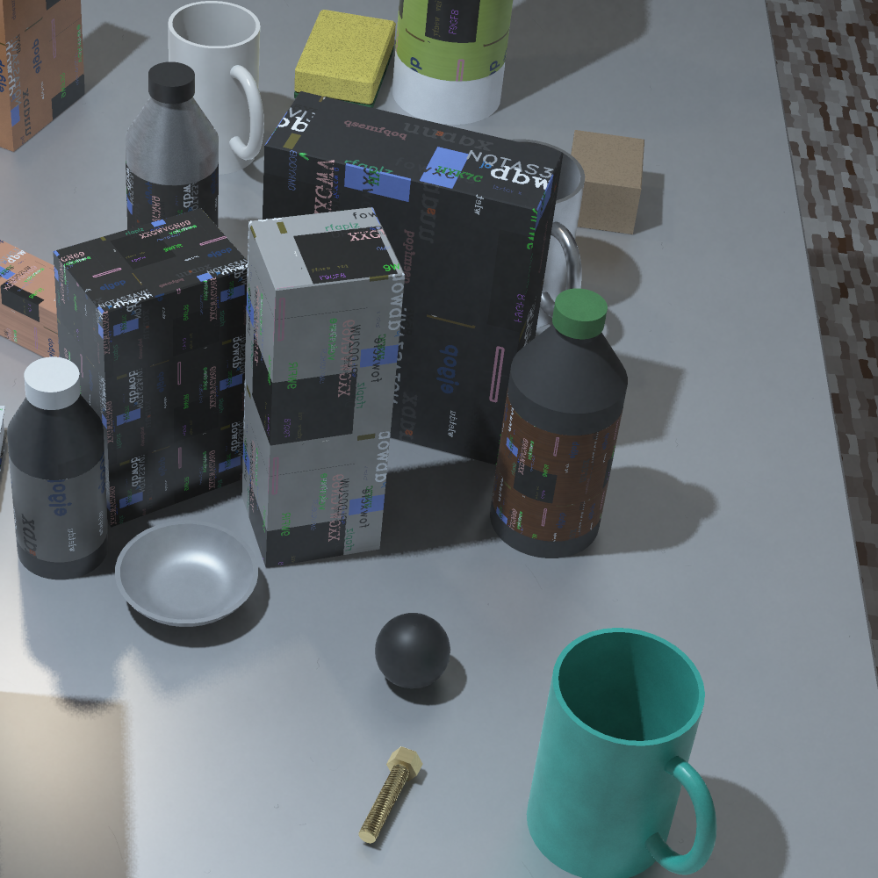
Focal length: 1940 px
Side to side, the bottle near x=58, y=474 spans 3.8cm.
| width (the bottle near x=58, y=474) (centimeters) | 3.8 |
